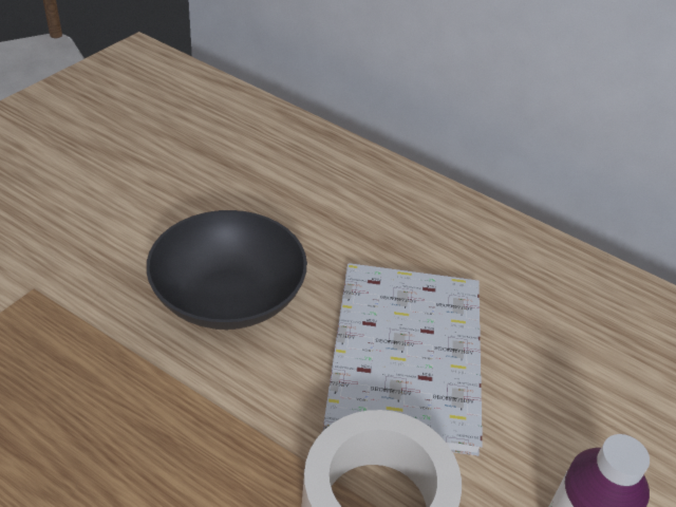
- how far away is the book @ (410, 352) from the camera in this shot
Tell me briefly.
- Looks like 68.2 cm.
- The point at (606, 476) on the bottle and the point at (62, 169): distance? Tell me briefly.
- Roughly 61.6 cm.
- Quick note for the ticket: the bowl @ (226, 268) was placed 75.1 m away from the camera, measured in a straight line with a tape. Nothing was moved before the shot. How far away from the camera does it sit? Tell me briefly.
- About 75.1 cm, going by the photo. Is 75.1 m a typo?
